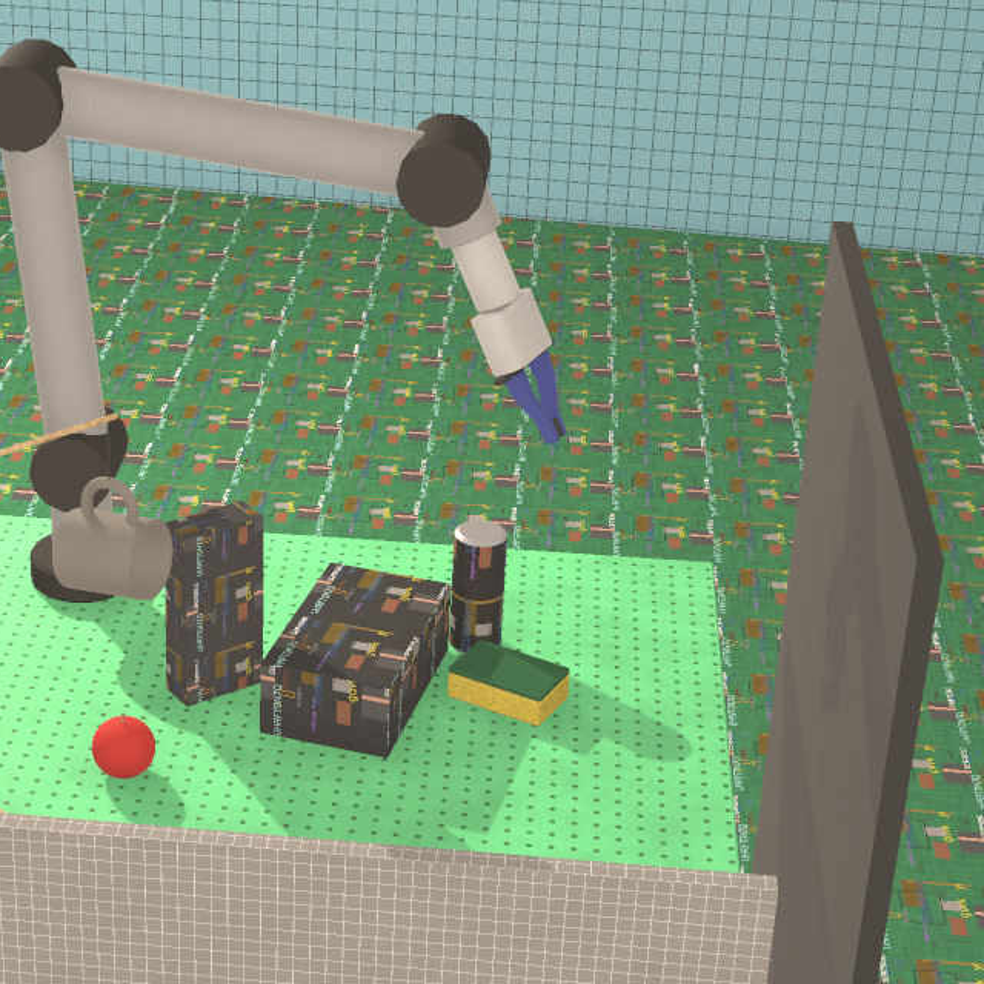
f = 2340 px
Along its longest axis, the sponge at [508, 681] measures 11 cm.
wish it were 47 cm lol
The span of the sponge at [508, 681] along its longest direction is 11 cm.
